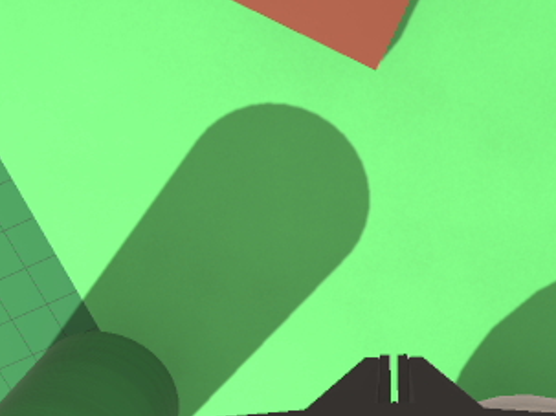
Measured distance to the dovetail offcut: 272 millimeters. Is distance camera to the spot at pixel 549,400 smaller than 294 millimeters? Yes
